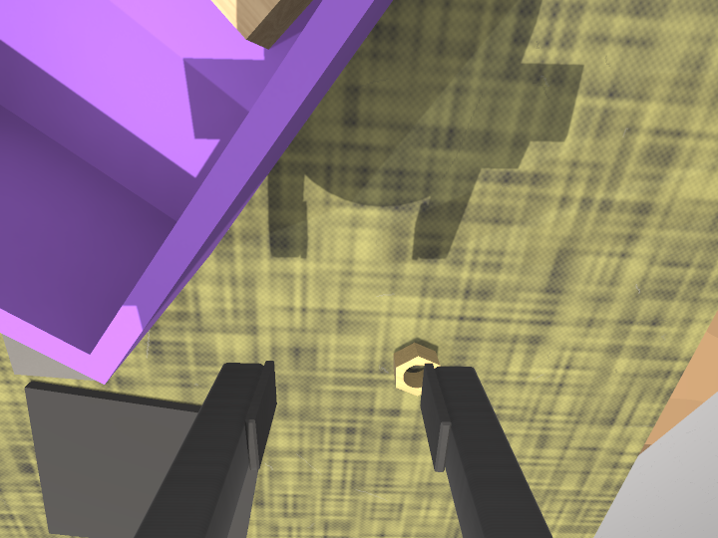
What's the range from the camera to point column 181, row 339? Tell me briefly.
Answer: Maybe 17.2 centimetres.
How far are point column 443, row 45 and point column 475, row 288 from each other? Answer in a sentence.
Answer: I'd say 9.2 centimetres.
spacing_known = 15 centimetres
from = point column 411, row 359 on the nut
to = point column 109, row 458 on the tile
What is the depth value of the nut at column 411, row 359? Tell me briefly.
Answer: 15.6 centimetres.
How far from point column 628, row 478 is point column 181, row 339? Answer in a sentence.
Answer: It comes to 131.7 centimetres.
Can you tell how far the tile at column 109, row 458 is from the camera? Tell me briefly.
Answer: 18.3 centimetres.
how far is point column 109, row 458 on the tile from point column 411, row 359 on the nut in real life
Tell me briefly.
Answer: Based on your figure, 15 centimetres.
